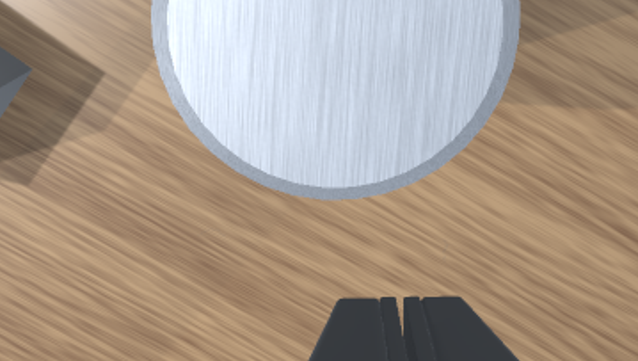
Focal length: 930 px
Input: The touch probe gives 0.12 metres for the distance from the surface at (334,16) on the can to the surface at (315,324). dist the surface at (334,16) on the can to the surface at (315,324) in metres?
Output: 0.12 metres.
